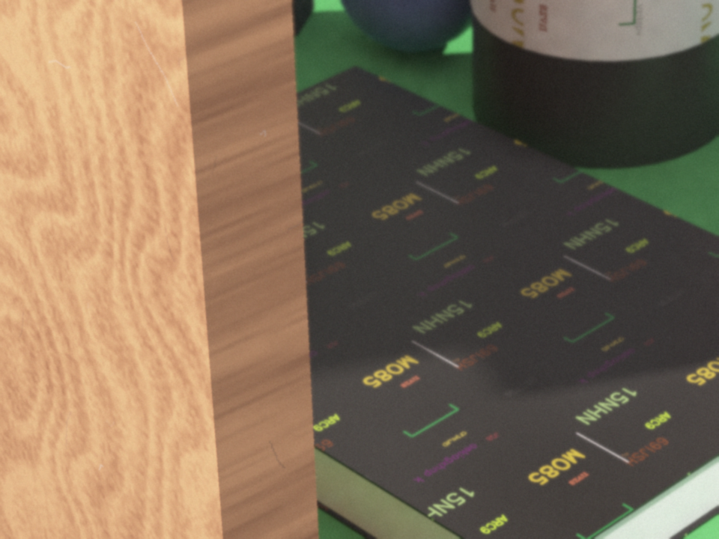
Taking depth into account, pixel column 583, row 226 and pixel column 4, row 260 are 317mm apart.
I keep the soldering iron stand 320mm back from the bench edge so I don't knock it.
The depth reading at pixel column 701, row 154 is 823mm.
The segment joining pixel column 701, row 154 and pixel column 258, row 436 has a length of 427mm.
